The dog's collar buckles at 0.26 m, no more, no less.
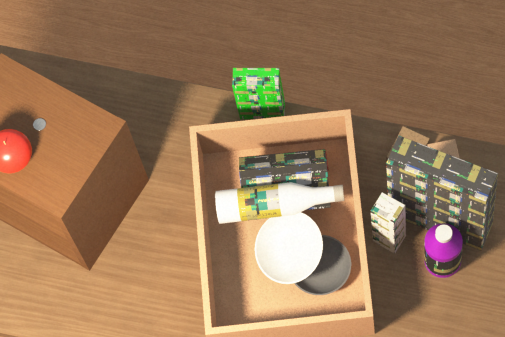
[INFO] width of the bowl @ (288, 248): 0.13 m
